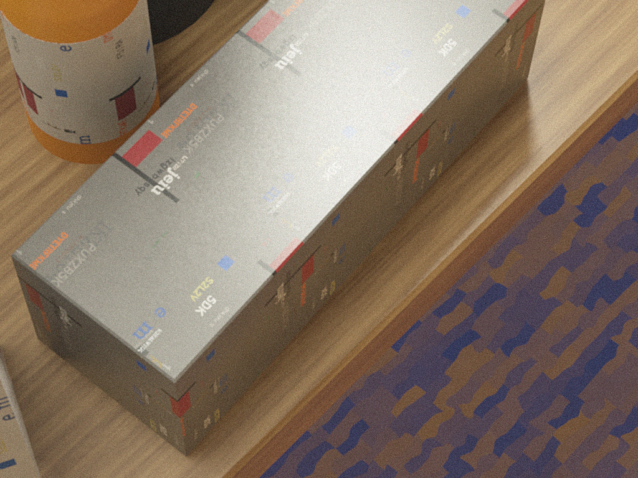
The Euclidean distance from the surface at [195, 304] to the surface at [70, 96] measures 103 millimeters.
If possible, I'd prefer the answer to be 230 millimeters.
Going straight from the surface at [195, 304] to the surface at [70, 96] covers 103 millimeters.
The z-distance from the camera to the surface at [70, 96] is 599 millimeters.
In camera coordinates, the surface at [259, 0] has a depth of 676 millimeters.
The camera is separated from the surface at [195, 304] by 541 millimeters.
